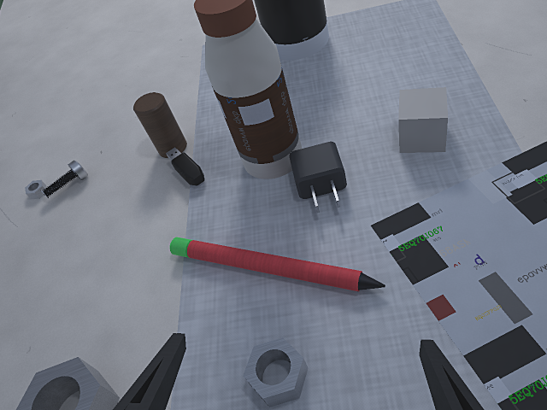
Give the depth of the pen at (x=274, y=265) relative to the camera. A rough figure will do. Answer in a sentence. Along the camera's viewing axis, the pen at (x=274, y=265) is 26 centimetres out.
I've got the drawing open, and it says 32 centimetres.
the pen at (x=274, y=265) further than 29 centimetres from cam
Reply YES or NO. YES.
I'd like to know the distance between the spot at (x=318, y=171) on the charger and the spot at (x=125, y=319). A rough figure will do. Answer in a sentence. The Euclidean distance from the spot at (x=318, y=171) on the charger to the spot at (x=125, y=319) measures 17 centimetres.
